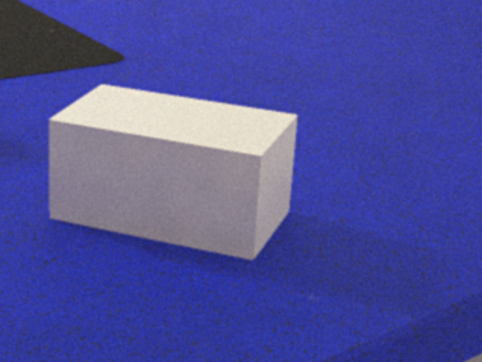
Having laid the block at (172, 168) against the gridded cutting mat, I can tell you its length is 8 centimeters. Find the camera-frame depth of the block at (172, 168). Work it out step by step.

True size ≈ 8.0 cm (your figure)
Edge pixels: (48, 152), (290, 189)
Size in pixels = √((290 − 48)² + (189 − 152)²) = 245 px
Focal length ≈ 1110 px
Distance = focal length × true size / size in pixels = 1110 × 8.0 / 245 = 36.2 cm
